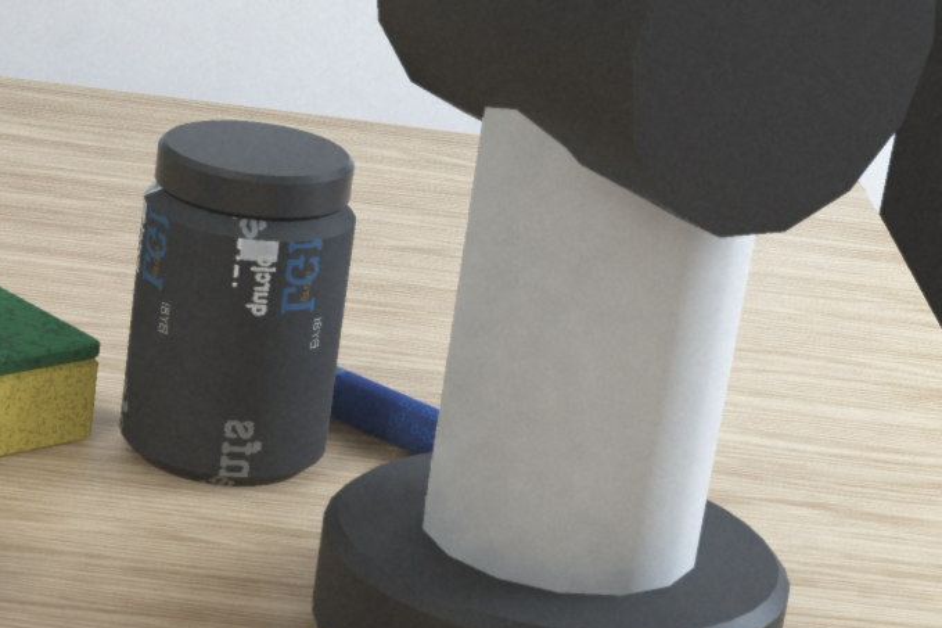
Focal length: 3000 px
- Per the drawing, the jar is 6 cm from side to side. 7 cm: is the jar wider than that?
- Nope
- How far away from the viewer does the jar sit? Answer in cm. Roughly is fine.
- Roughly 84 cm
